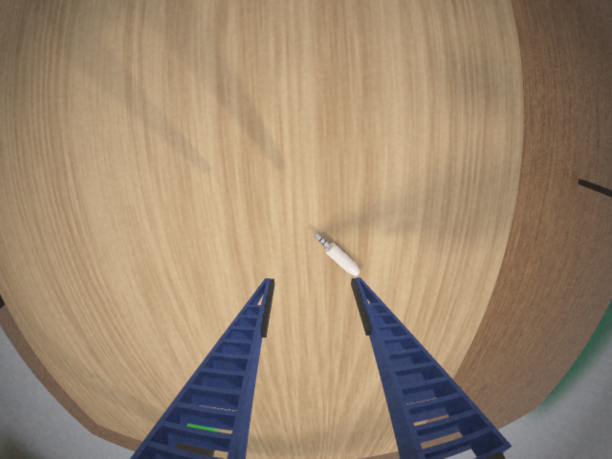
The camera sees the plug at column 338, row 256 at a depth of 17.3 cm.
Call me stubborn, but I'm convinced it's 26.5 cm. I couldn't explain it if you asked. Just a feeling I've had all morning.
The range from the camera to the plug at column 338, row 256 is 17.3 cm.
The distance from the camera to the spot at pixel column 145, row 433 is 33.1 cm.
